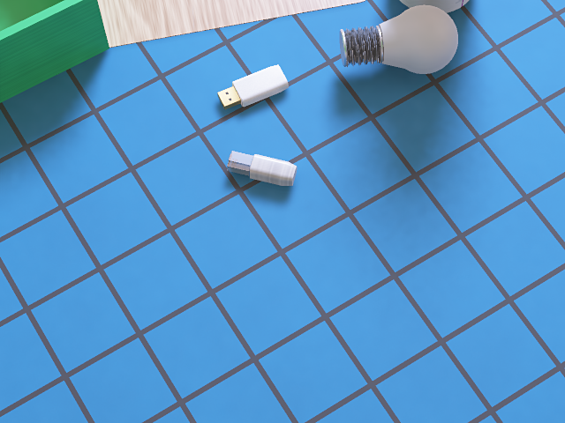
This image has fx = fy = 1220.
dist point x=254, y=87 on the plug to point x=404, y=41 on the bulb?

103 millimeters.

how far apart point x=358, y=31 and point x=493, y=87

99 millimeters.

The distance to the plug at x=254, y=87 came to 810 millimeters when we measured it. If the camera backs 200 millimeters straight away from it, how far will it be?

1010 millimeters.

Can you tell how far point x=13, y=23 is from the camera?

840 millimeters.

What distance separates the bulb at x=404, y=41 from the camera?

791 millimeters.

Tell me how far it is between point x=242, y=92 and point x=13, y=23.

170 millimeters.

